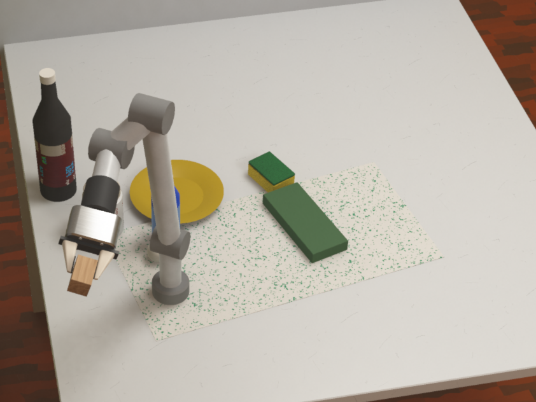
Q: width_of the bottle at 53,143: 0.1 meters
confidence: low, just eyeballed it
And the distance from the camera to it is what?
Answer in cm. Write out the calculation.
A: Actual size ≈ 7.5 cm
Edges: (33, 136), (71, 133)
Size in pixels = √((71 - 33)² + (136 - 133)²) = 38 px
Focal length ≈ 1270 px
Distance = focal length · actual size / size in pixels = 1270 · 7.5 / 38 = 250.7 cm
